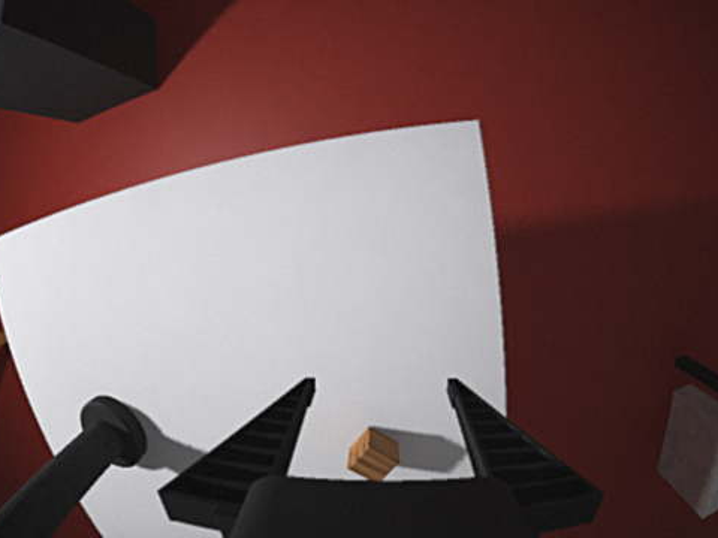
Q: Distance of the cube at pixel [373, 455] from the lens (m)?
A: 0.31 metres.
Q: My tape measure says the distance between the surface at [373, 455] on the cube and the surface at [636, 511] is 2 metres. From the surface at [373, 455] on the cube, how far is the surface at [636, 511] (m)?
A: 2 metres.
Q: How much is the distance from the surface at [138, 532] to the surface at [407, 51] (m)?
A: 1.297 metres.
